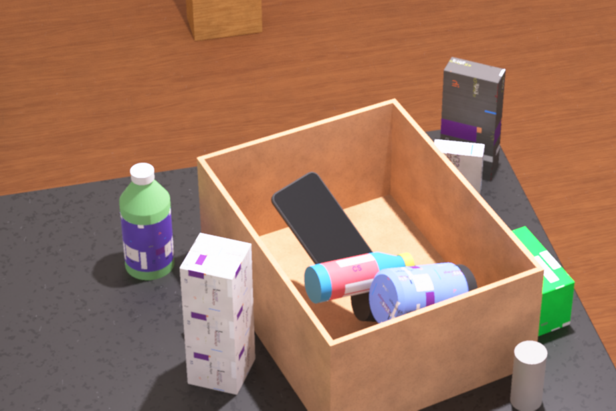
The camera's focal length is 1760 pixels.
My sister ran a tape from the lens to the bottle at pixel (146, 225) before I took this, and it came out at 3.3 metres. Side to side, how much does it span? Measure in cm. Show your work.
Depth = 330.0 cm, as given
Edge pixels: (121, 223), (171, 219)
Apparent span = √((171 − 121)² + (223 − 219)²) = 50 px
True span = depth × apparent span / focal length = 330.0 × 50 / 1760 = 9.4 cm
